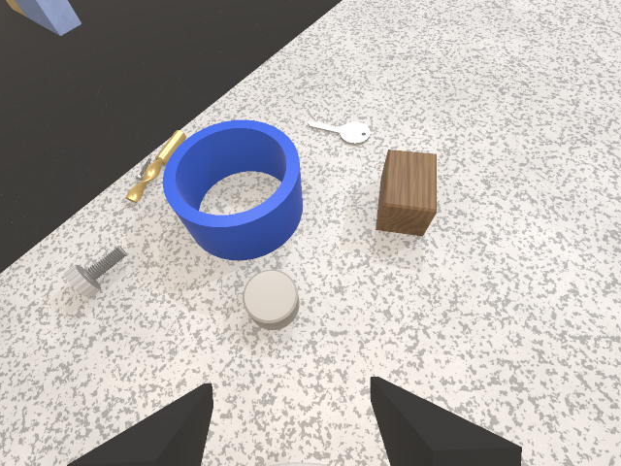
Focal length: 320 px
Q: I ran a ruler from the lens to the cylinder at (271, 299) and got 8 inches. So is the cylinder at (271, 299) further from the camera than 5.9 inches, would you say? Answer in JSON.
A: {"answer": true}
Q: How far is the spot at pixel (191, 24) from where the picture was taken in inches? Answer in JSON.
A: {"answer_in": 73}
